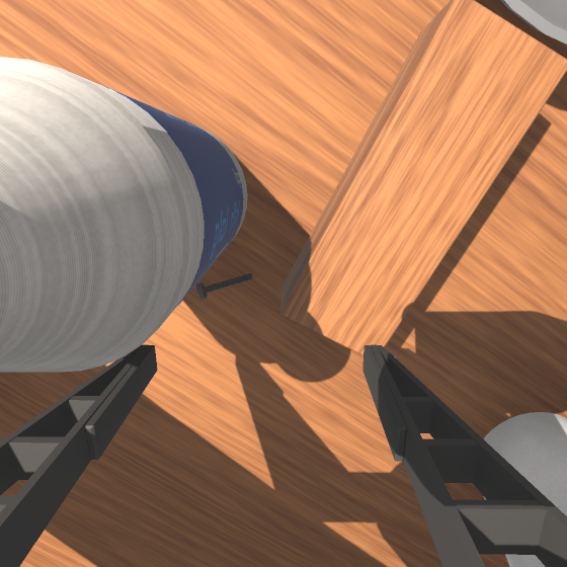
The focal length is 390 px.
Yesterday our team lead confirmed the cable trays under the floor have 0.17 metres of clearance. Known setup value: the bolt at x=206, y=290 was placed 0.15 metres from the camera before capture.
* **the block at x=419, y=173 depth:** 0.11 metres
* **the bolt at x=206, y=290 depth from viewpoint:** 0.15 metres
